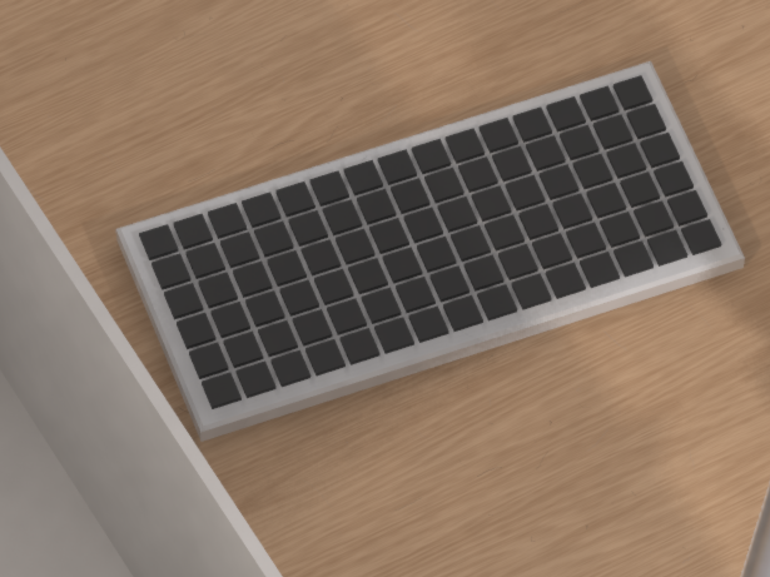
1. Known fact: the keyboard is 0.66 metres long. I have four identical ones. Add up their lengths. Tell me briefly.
It works out to 2.64 metres.
